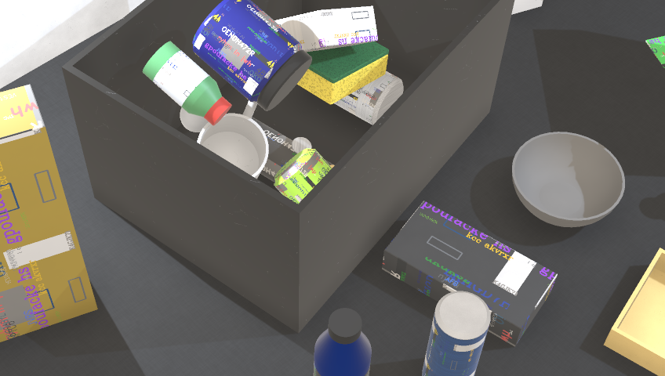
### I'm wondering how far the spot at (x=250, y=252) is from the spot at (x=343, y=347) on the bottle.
~17.1 cm

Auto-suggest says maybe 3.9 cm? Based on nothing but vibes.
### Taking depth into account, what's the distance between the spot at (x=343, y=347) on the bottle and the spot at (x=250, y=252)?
~17.1 cm

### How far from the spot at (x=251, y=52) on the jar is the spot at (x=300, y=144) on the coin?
~15.7 cm

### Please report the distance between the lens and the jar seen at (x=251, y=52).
~108.9 cm

